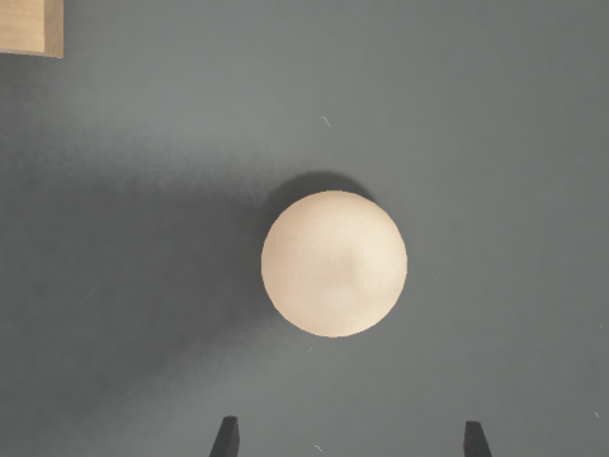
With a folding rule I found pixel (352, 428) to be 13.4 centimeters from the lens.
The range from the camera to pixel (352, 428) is 13.4 centimeters.
